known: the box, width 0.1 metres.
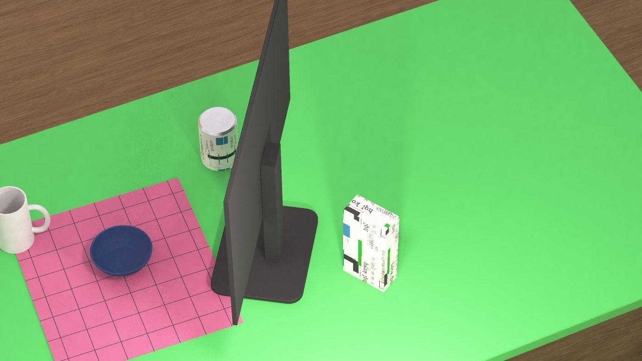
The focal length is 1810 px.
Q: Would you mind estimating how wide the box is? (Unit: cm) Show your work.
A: Physical span = 10.0 cm (given)
There's nothing to calculate: the width is 10.0 cm.
